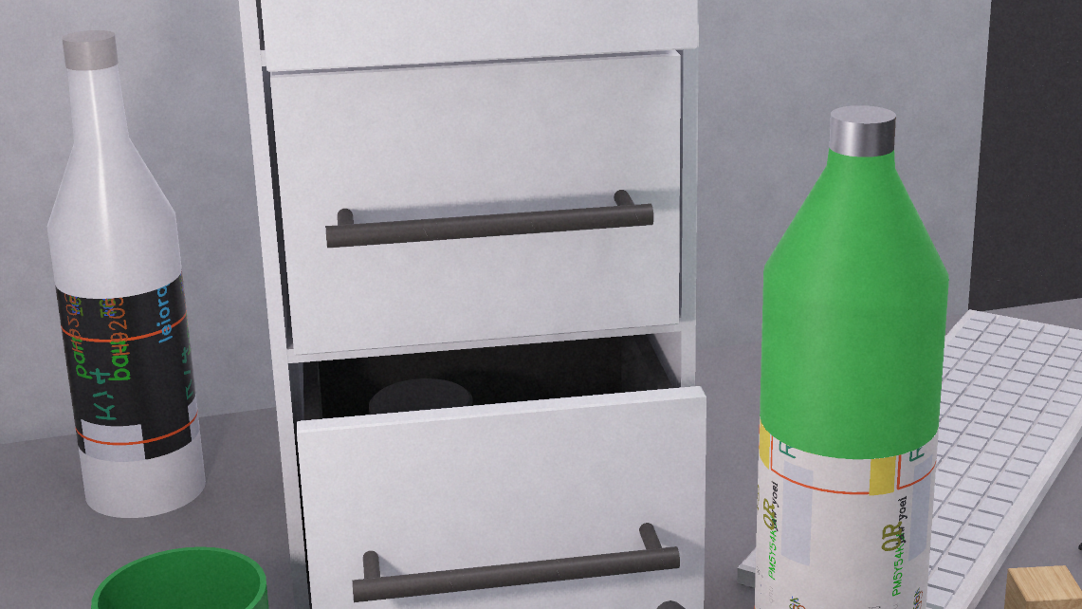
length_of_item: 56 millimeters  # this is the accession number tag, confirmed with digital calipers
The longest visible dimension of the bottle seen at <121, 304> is 306 millimeters.
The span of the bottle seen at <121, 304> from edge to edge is 74 millimeters.
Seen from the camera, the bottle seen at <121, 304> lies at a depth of 990 millimeters.
